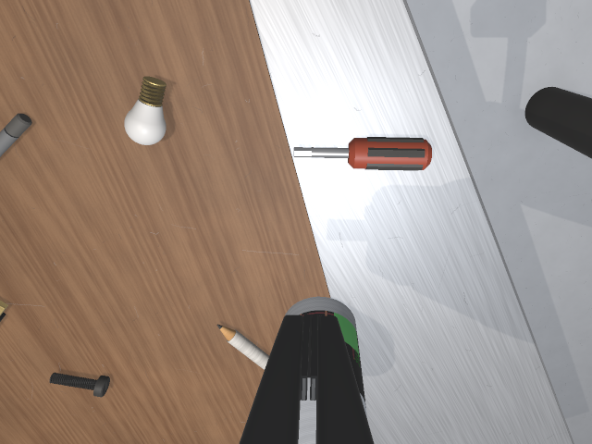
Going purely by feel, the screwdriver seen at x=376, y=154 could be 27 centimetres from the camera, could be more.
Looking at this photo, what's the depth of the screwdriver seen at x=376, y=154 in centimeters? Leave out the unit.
22.5
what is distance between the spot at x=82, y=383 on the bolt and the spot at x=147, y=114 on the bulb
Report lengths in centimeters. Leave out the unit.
22.2
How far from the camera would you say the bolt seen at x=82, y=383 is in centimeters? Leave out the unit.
32.4
